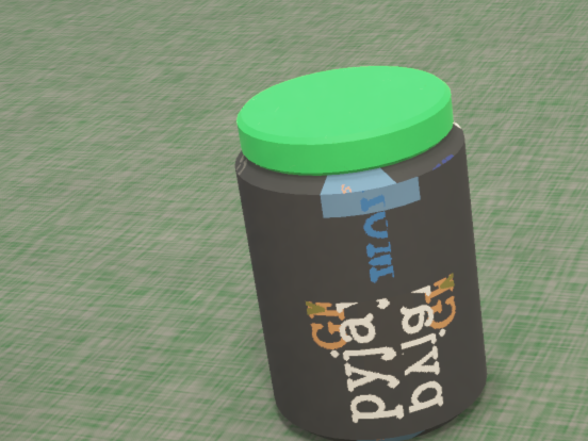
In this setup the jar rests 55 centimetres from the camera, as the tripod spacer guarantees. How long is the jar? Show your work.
Distance from the camera ≈ 55.0 cm (given)
Endpoints: (335, 69), (397, 440)
Size in pixels = √((397 - 335)² + (440 - 69)²) = 376 px
Focal length ≈ 1390 px
Physical size = distance from the camera × size in pixels / focal length = 55.0 × 376 / 1390 = 14.9 cm
